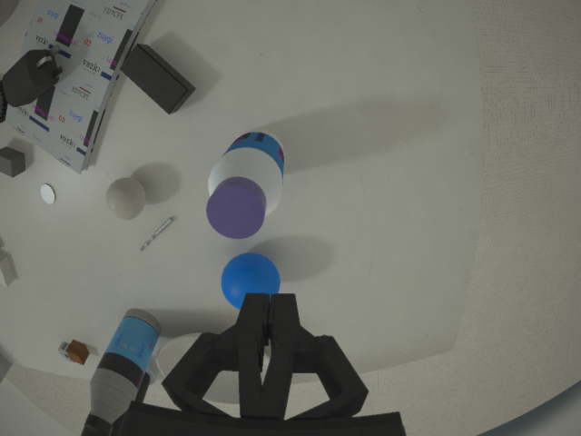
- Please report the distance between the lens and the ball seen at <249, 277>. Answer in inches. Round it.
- 10 inches.
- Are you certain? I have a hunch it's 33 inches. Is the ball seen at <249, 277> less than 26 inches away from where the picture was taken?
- Yes.
